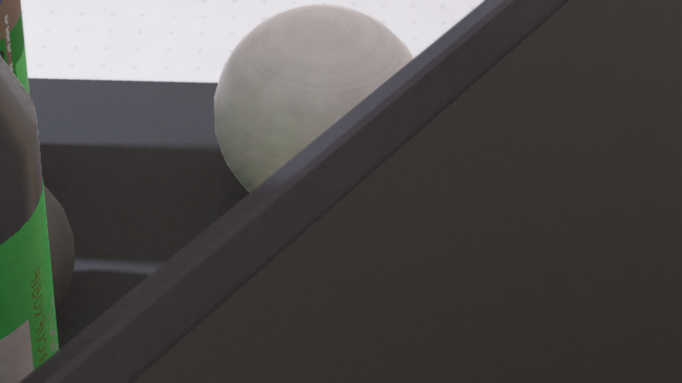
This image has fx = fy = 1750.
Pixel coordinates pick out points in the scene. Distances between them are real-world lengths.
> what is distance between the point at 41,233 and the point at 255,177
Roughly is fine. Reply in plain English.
Taking depth into account, the point at 41,233 and the point at 255,177 are 15 cm apart.
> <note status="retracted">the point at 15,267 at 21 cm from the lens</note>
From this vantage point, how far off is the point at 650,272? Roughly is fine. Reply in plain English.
The point at 650,272 sits 39 cm from the camera.
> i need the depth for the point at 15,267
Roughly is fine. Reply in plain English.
The range from the camera to the point at 15,267 is 42 cm.
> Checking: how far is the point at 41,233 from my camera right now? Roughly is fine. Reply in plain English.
The point at 41,233 has a depth from the camera of 43 cm.
